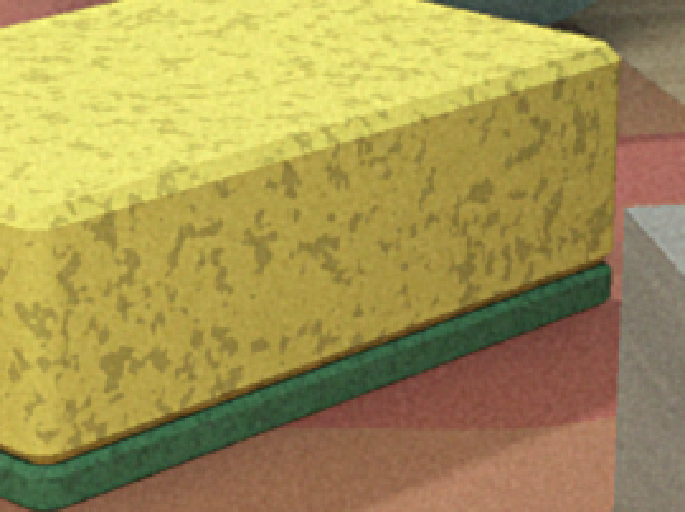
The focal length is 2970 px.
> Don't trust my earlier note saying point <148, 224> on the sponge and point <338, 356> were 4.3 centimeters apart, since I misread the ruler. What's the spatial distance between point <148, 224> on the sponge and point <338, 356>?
Close to 4.4 centimeters.
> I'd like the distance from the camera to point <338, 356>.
Point <338, 356> sits about 38.9 centimeters away.
